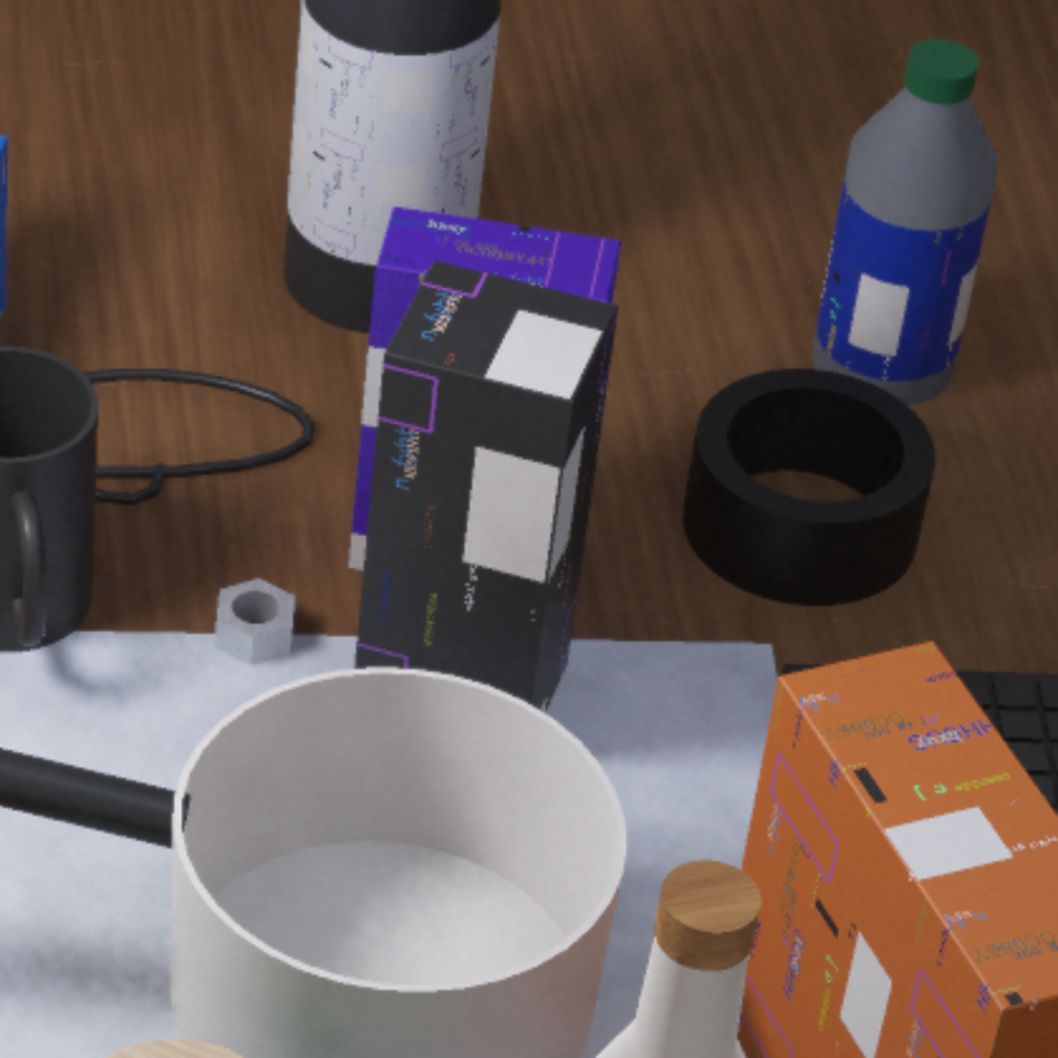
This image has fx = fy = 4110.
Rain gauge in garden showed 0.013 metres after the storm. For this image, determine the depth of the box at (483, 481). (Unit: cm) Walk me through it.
Physical size ≈ 9.0 cm
Endpoints: (375, 470), (590, 501)
Size in pixels = √((590 - 375)² + (501 - 470)²) = 217 px
Distance from the camera = focal length · physical size / size in pixels = 4110 · 9.0 / 217 = 170.5 cm
